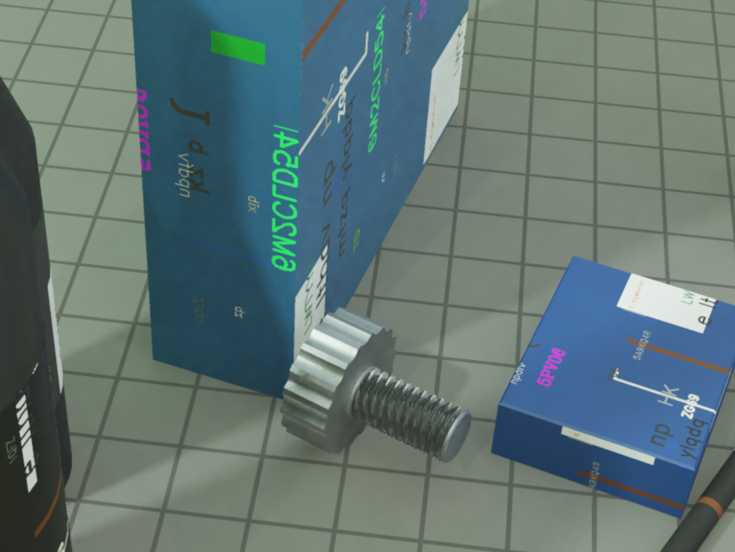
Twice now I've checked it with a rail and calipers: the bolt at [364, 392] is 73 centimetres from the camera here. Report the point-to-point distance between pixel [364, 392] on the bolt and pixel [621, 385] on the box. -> Straight line: 12.4 centimetres.
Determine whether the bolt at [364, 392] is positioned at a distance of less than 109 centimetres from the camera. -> yes
